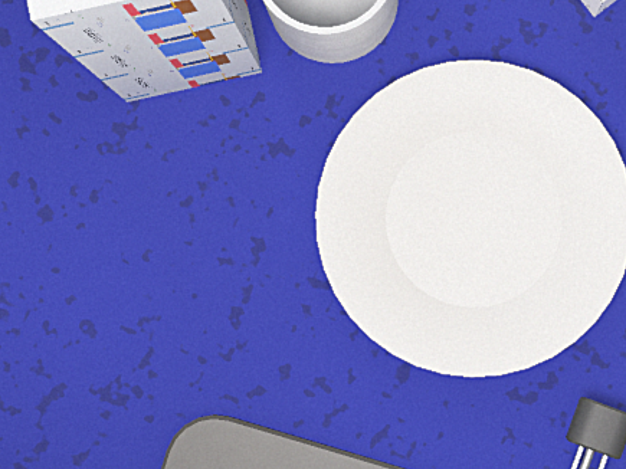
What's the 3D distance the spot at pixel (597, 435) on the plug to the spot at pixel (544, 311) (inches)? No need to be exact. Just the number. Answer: 3
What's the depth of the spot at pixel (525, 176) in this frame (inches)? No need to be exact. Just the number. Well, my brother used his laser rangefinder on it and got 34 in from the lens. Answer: 34
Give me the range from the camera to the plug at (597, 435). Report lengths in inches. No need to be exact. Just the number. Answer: 33
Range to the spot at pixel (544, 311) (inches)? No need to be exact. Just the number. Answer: 34
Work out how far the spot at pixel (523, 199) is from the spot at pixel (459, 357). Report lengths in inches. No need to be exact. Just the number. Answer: 3
